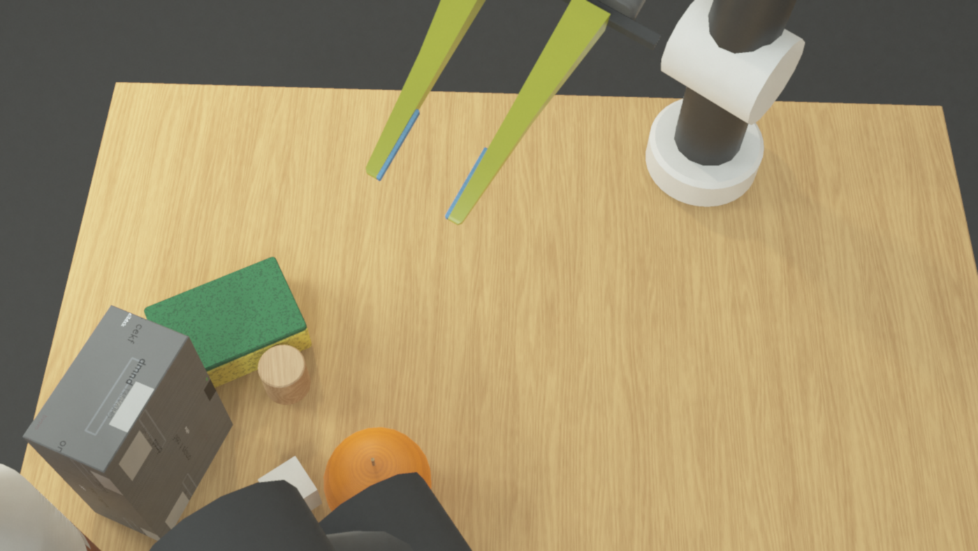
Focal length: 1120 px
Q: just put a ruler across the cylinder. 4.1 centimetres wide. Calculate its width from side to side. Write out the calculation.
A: Real size ≈ 4.1 cm (your figure)
There's nothing to calculate: the width is 4.1 cm.
